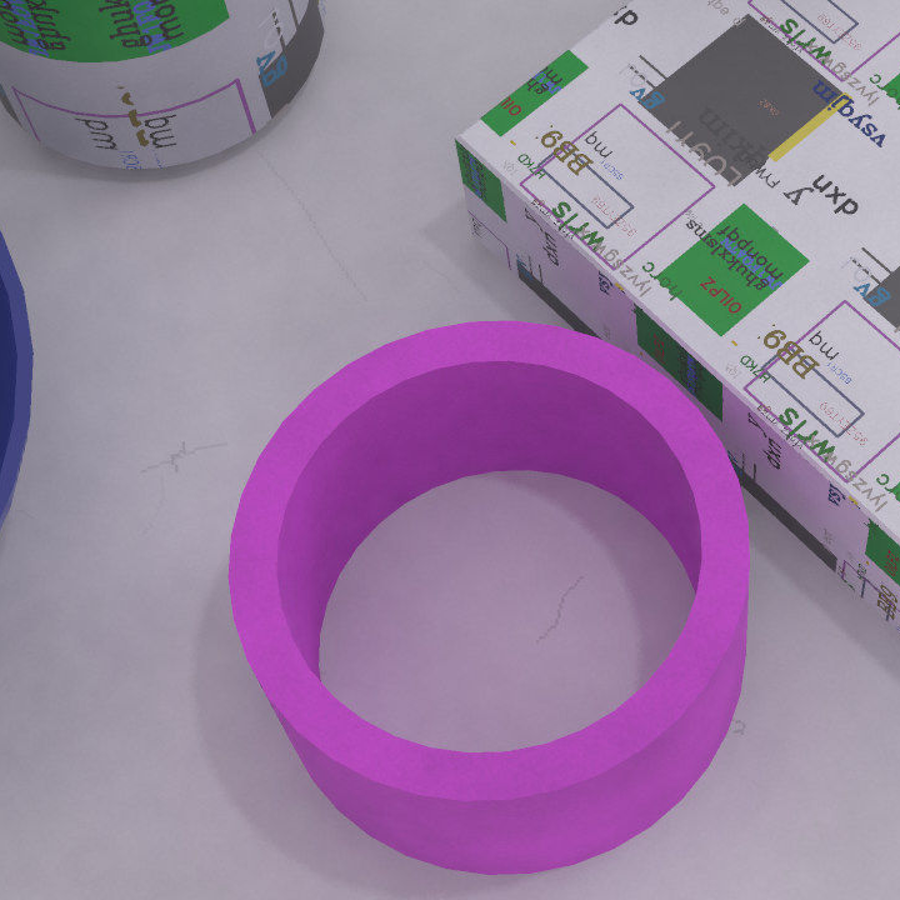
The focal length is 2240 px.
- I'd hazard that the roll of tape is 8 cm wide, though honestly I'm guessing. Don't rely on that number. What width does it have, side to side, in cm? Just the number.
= 9
